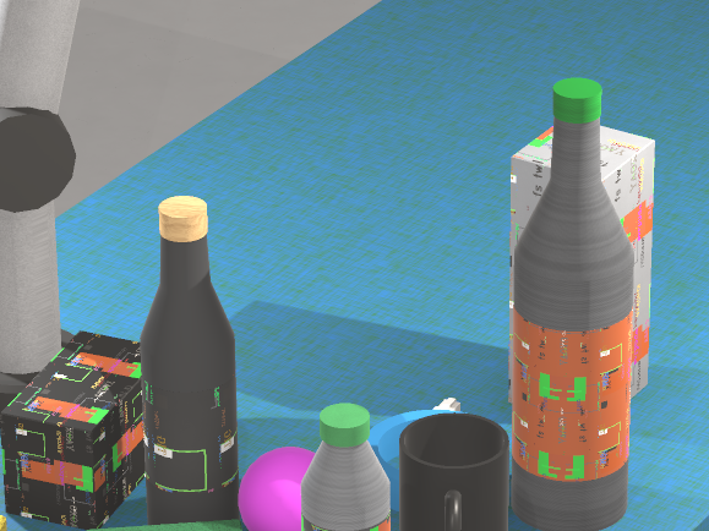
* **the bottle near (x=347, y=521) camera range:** 7.6ft
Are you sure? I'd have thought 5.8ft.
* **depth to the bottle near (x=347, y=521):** 7.6ft
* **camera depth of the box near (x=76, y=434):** 8.1ft
